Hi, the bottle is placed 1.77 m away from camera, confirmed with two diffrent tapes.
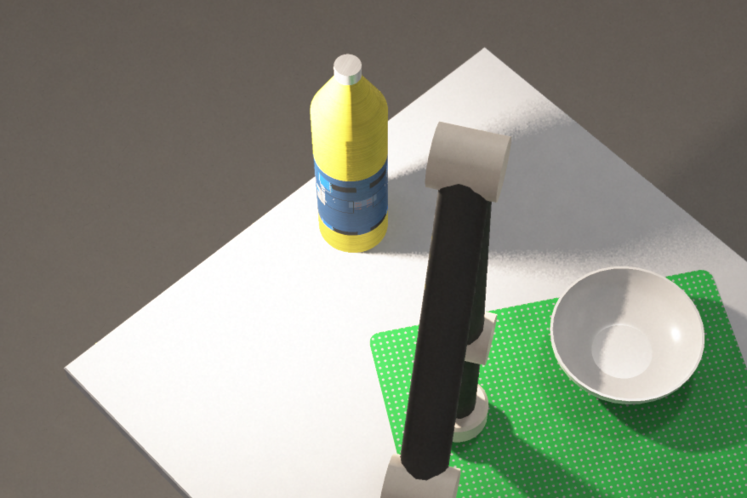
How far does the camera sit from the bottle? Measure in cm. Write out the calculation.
Distance ≈ 177.0 cm (your figure)
No estimate is needed, so the answer is 177.0 cm.
